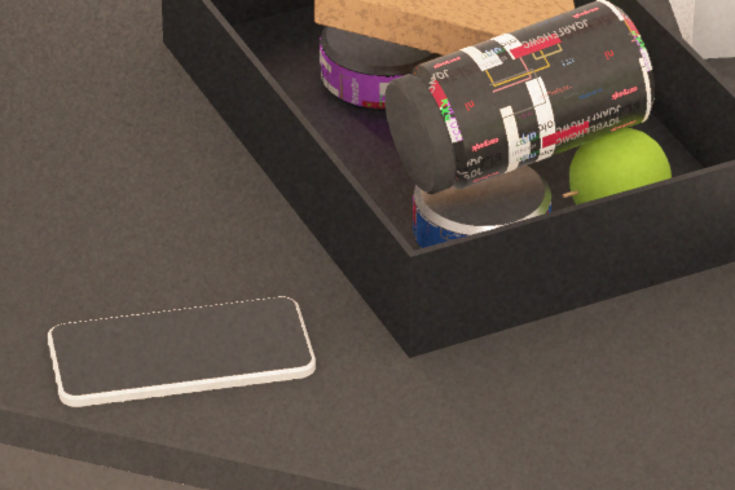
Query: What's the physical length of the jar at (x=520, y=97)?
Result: It measures roughly 0.16 meters.
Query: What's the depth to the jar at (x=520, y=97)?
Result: 1.97 meters from the camera.
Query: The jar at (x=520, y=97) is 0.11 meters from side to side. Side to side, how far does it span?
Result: According to the information above, 0.11 meters.
